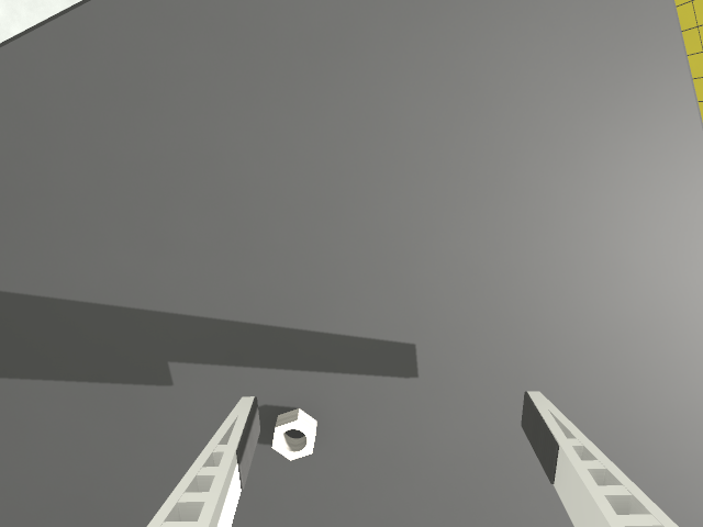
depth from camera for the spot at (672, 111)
Approx. 6.3 inches
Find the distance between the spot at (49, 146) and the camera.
Approx. 6.4 inches
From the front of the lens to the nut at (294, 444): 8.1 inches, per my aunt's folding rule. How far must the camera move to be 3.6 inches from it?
4.5 inches
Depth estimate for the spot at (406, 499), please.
Approx. 8.6 inches
